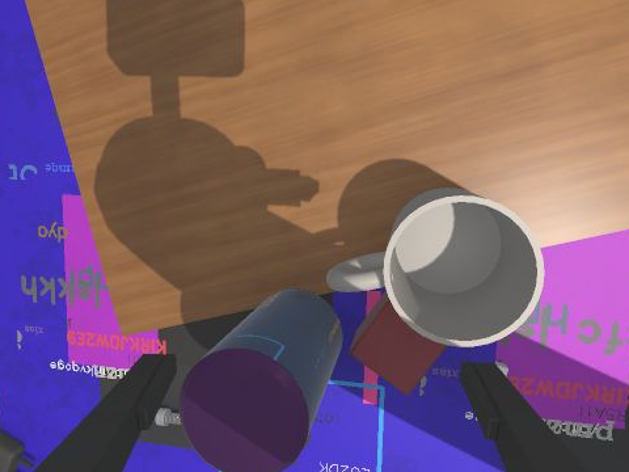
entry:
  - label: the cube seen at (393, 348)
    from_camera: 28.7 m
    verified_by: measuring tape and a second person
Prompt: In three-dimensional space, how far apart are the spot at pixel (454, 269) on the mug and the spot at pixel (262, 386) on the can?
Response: They're about 15.5 cm apart.

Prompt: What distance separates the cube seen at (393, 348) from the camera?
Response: 28.7 m can't be right. It looks like about 28.7 cm.

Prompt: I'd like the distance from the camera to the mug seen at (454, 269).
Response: Depth: 31.2 cm.

